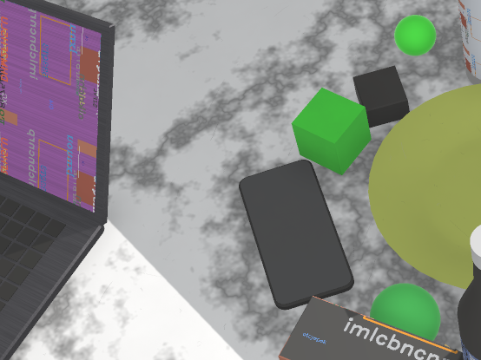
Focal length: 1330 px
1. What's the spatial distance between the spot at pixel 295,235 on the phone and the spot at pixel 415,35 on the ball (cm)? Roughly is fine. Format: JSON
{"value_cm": 23}
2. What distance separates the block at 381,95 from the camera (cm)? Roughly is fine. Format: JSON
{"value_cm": 124}
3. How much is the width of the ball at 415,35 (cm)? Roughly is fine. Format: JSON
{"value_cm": 4}
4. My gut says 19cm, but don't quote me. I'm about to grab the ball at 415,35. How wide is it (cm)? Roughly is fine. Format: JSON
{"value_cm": 4}
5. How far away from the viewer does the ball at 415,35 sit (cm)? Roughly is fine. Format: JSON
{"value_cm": 127}
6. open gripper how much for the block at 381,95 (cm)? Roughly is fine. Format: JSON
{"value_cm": 4}
